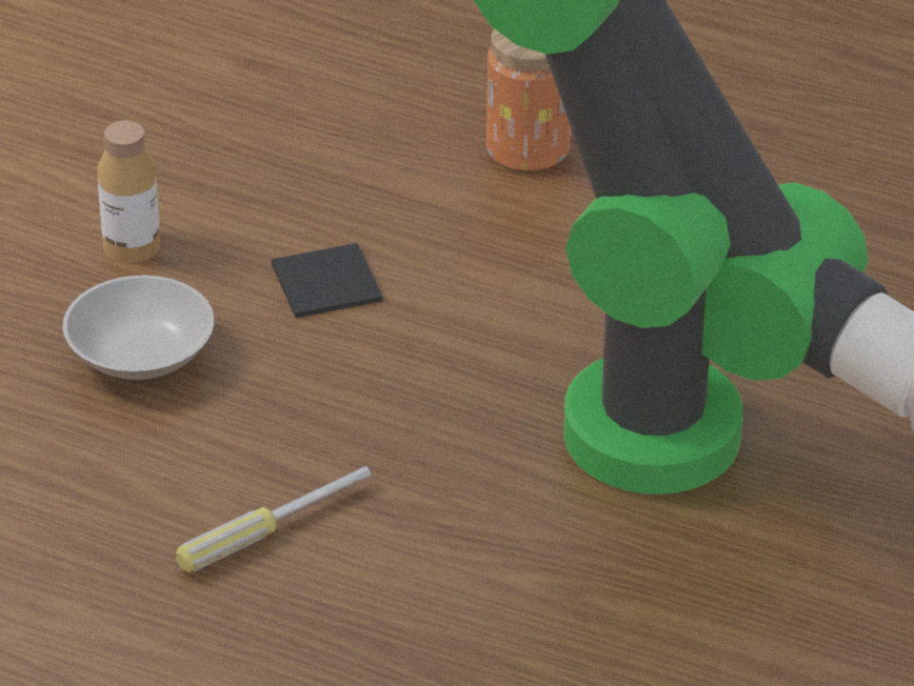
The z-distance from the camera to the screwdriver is 2.44 m.
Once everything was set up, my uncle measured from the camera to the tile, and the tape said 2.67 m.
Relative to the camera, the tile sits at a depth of 2.67 m.
